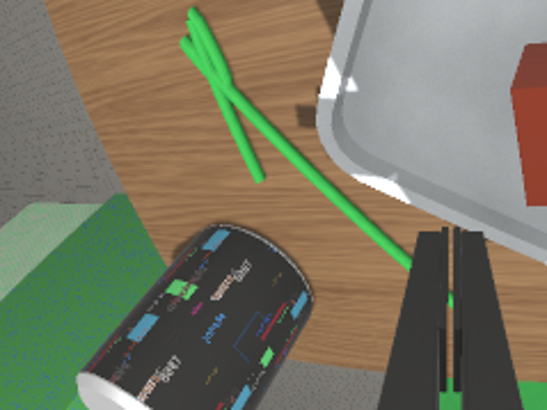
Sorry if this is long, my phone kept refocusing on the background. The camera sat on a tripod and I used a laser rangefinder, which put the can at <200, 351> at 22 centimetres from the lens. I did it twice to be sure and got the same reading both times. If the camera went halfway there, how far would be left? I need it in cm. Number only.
11
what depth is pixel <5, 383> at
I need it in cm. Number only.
109.2
